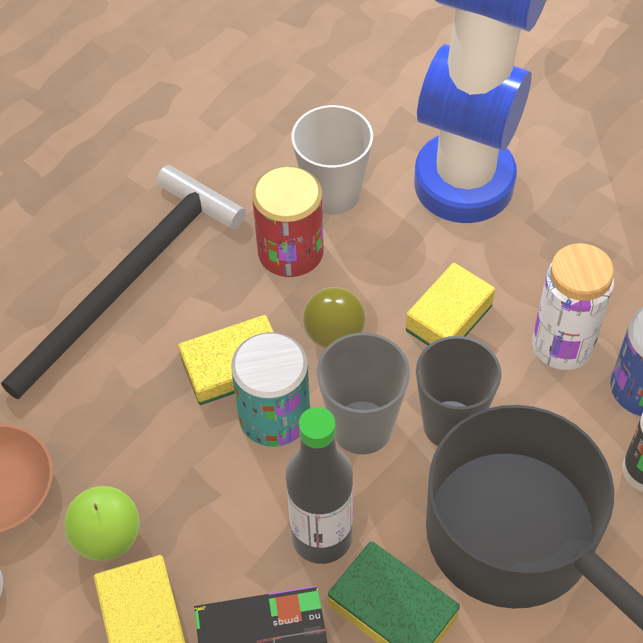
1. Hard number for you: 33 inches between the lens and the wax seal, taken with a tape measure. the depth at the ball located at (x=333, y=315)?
Its depth is about 52 inches.
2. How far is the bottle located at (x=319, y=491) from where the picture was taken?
Maybe 43.9 inches.
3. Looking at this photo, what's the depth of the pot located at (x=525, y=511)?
The depth is 49.7 inches.
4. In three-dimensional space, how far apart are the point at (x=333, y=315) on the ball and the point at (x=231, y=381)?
It comes to 4.9 inches.
